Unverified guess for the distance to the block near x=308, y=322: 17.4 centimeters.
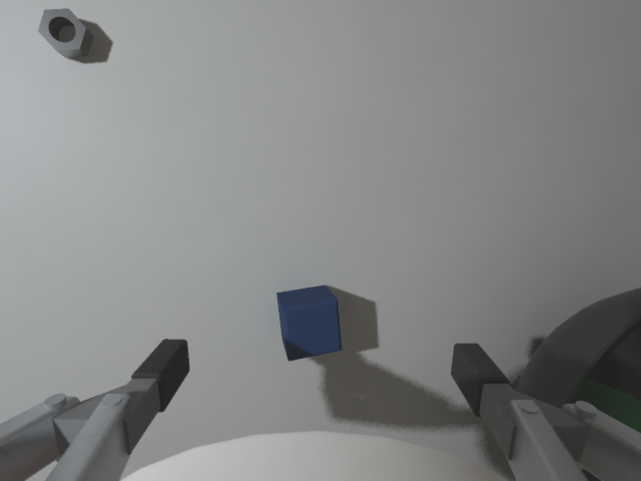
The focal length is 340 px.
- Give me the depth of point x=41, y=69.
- 15.2 centimeters
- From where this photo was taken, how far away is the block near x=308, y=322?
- 16.9 centimeters
